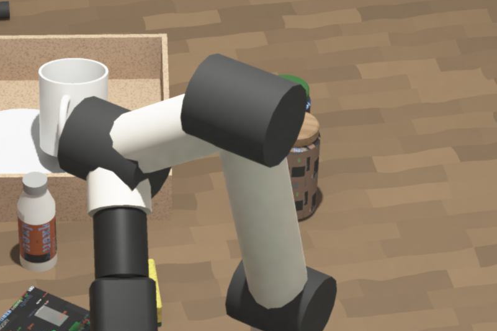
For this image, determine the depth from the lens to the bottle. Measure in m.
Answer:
~2.56 meters.
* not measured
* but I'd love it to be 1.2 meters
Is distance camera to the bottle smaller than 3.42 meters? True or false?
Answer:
True.
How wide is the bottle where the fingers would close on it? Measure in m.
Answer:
~0.05 meters.
